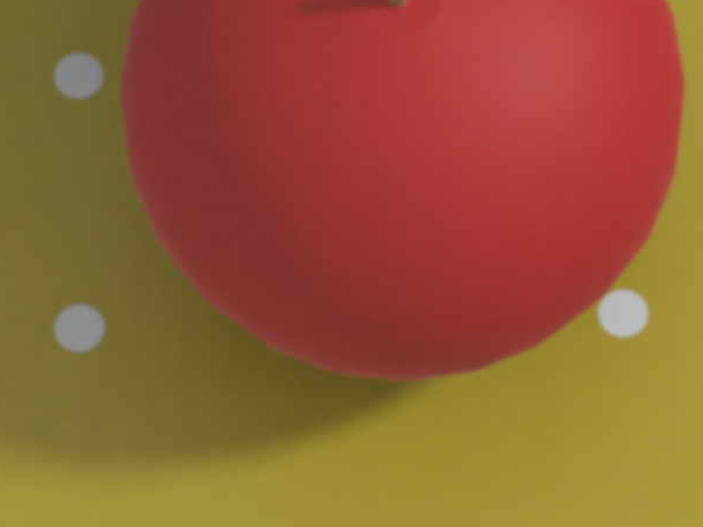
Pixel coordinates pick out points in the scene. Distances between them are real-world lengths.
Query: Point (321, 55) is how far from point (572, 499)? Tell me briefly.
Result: 88 millimetres or so.
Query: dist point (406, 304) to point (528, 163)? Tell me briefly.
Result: Around 26 millimetres.
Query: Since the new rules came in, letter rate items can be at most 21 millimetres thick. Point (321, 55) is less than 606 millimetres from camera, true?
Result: no
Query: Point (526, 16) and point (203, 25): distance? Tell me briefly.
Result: roughly 44 millimetres
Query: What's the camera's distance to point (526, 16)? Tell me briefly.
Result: About 720 millimetres.
